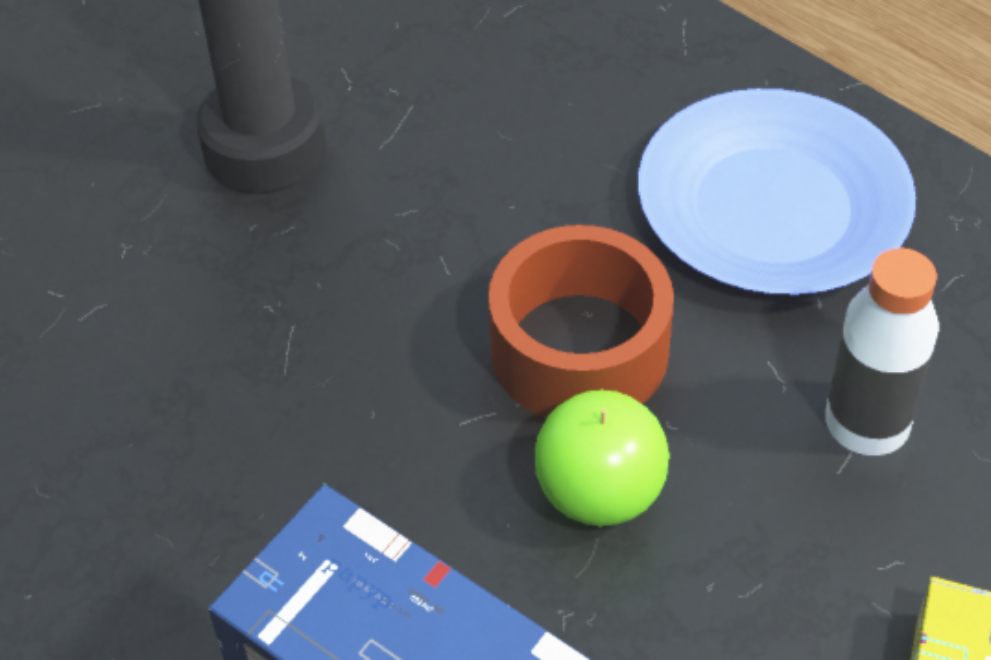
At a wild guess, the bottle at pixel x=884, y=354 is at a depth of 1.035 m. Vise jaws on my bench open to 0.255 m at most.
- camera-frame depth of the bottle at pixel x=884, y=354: 0.79 m.
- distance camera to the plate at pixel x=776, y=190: 0.972 m.
